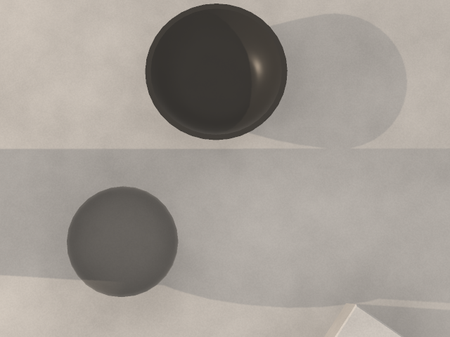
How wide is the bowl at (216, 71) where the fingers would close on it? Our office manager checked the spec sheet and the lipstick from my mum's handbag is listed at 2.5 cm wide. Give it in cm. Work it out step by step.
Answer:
Depth ~ 39.0 cm
Opposite edges: (167, 23), (265, 120)
Apparent size = sqrt((265 - 167)**2 + (120 - 23)**2) = 138 px
Focal length ~ 720 px
True size = depth * apparent size / focal length = 39.0 * 138 / 720 = 7.5 cm
